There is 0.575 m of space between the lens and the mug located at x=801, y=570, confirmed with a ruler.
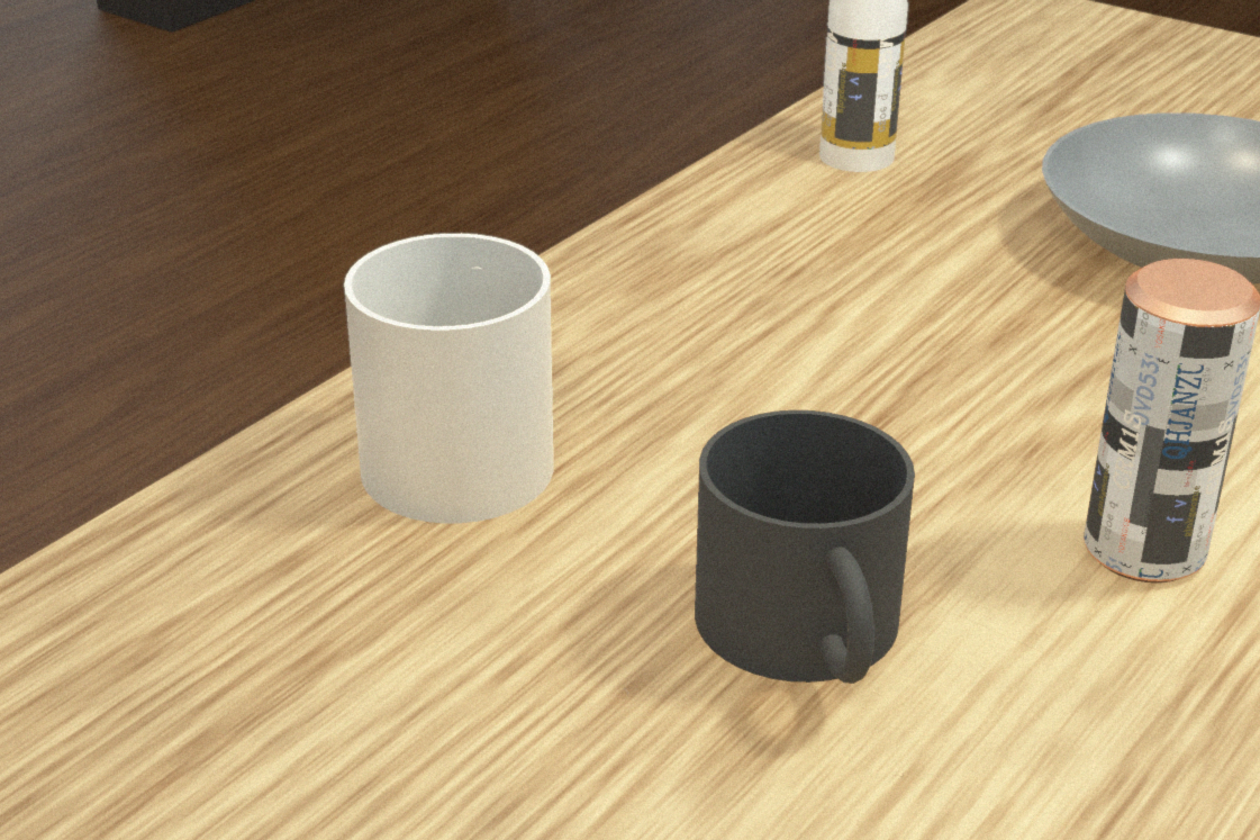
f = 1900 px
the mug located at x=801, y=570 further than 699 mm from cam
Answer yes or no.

no

